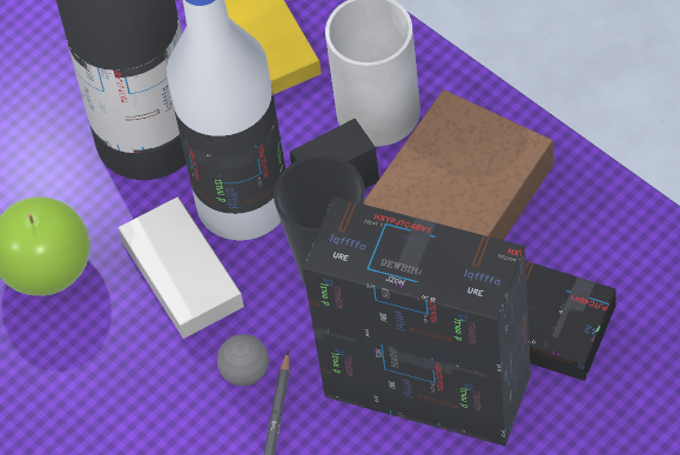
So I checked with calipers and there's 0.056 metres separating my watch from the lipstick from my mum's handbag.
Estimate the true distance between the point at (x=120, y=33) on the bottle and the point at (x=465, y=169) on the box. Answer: approx 0.3 metres
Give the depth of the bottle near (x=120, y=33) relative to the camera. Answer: 2.12 metres.
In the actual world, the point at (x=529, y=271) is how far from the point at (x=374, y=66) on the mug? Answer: About 0.2 metres, straight-line.
